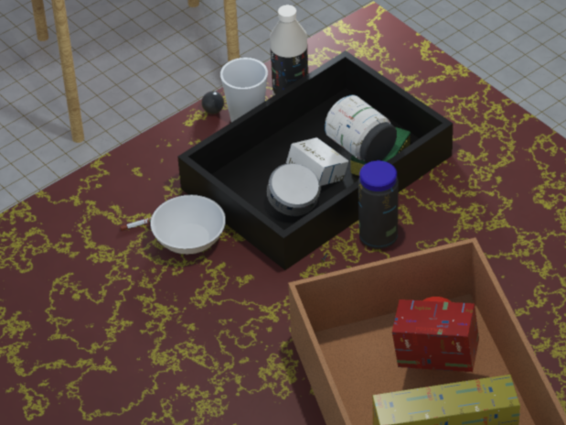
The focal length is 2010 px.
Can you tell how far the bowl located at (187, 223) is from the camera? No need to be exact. Roughly 11 feet from the viewpoint.
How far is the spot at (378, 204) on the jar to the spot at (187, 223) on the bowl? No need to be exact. Looks like 1 foot.
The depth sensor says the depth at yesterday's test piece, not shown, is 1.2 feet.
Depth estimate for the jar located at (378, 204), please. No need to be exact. 10 feet from the camera.
